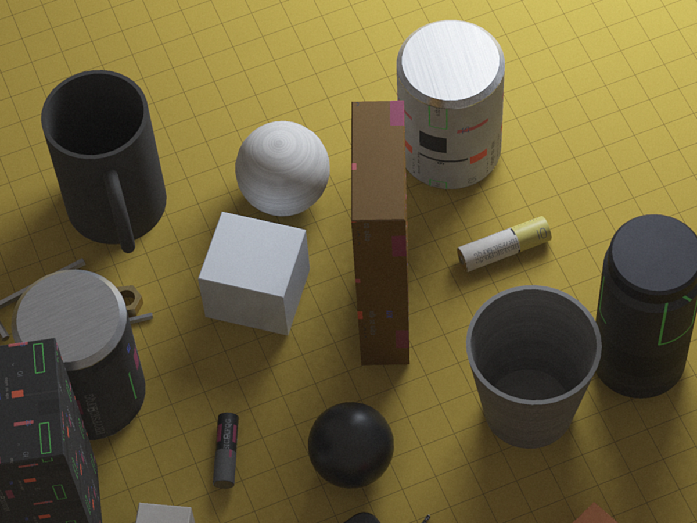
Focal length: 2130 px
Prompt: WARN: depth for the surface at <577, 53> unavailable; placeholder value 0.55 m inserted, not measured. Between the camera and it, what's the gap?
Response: 1.58 m

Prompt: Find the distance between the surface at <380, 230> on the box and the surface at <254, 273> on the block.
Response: 0.16 m

